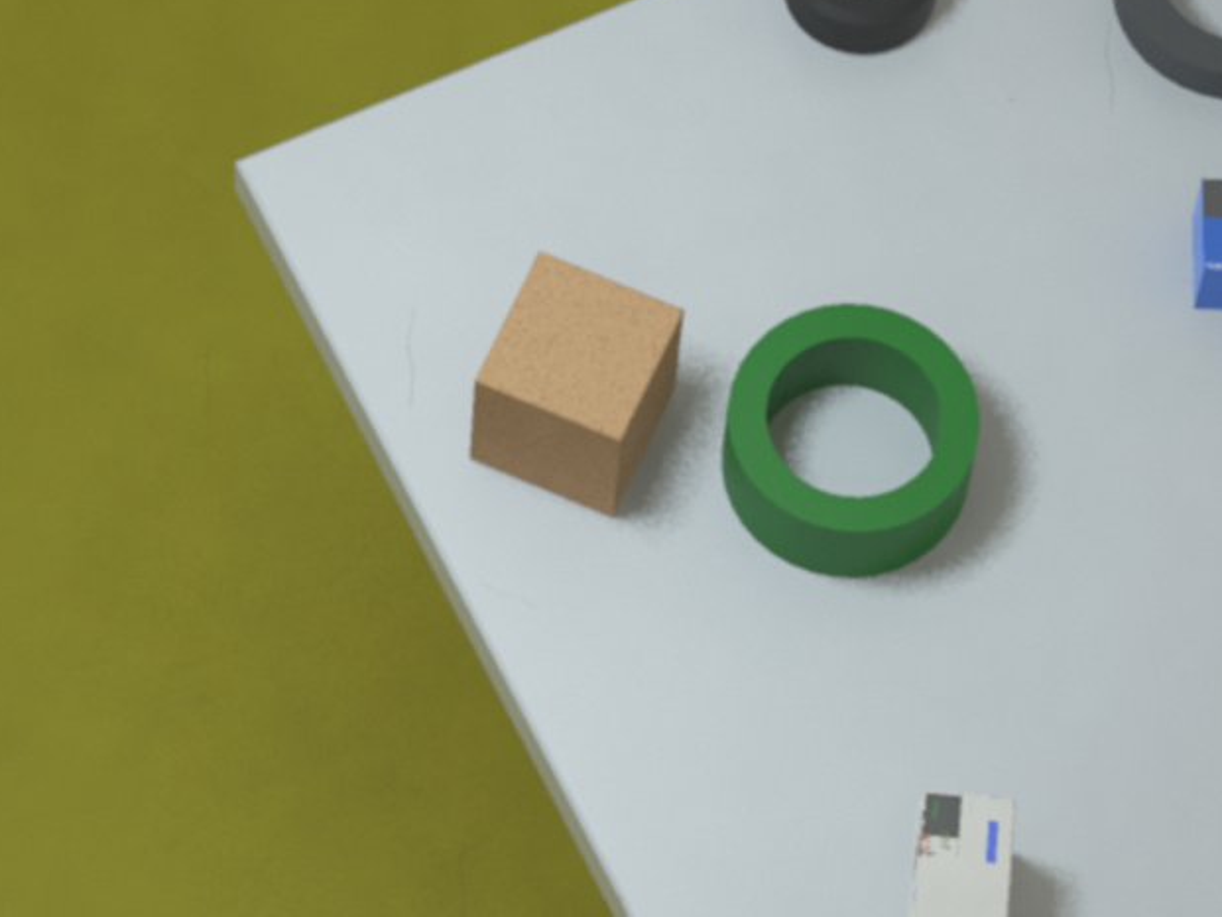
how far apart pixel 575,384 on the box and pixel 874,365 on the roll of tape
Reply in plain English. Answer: Just about 0.15 m.
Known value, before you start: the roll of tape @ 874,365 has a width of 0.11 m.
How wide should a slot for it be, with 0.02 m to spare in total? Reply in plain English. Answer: It works out to 0.13 m.
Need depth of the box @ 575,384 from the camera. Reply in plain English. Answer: 3.31 m from the camera.
